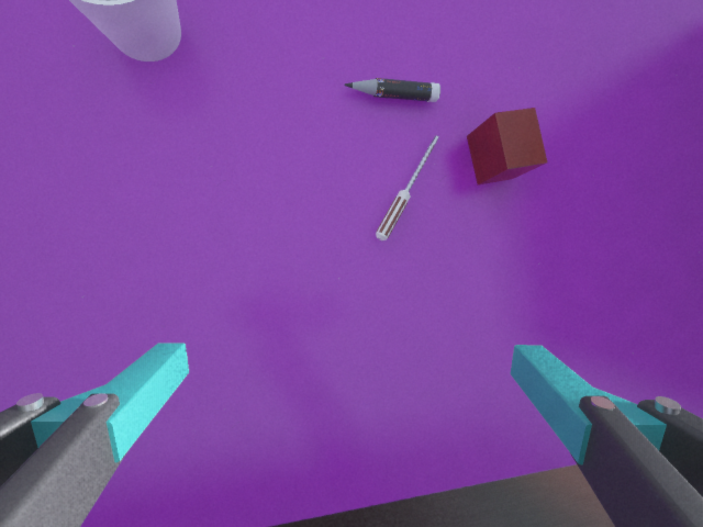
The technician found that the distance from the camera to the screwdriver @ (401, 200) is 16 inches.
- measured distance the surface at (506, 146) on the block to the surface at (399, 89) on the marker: 5 inches
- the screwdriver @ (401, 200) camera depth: 16 inches
